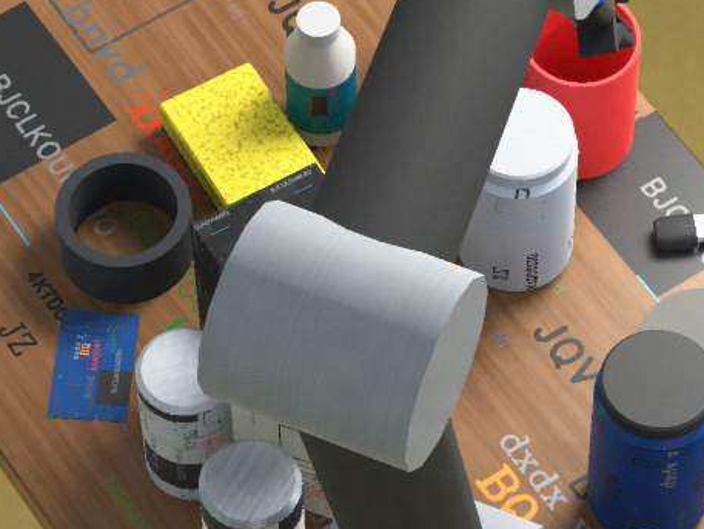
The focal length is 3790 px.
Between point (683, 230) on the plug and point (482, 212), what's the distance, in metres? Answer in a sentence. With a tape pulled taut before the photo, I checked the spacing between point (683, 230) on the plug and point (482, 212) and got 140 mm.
A straight line from point (683, 230) on the plug to point (482, 212) would be 0.14 m long.
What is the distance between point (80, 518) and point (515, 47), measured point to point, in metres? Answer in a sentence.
From point (80, 518) to point (515, 47) it is 0.55 m.
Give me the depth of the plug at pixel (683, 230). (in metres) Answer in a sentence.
Along the camera's viewing axis, the plug at pixel (683, 230) is 2.23 m out.
